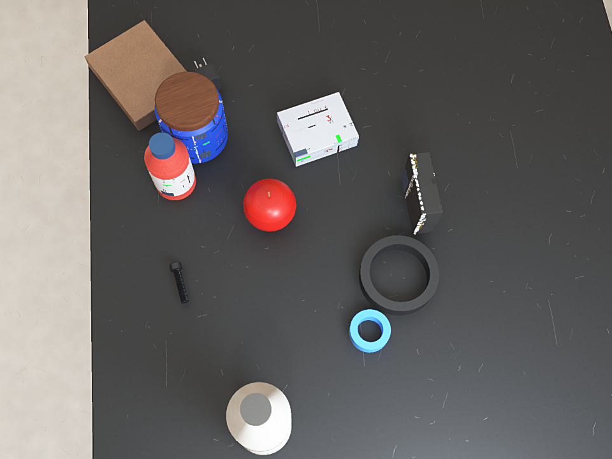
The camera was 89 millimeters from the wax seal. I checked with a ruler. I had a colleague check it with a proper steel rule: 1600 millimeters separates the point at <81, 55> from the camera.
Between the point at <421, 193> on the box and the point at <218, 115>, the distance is 223 millimeters.
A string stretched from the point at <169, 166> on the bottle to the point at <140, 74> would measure 155 millimeters.
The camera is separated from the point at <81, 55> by 1600 millimeters.
